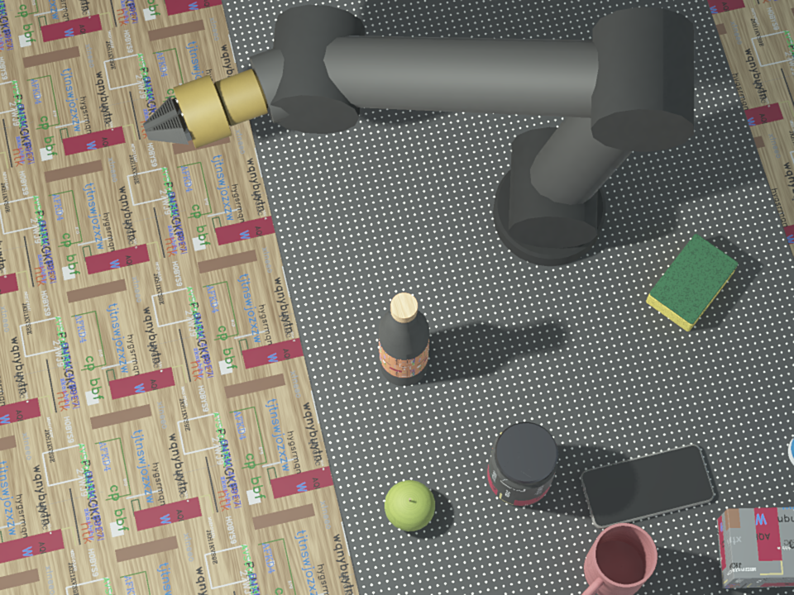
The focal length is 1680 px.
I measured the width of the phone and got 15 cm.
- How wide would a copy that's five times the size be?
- 75 cm.
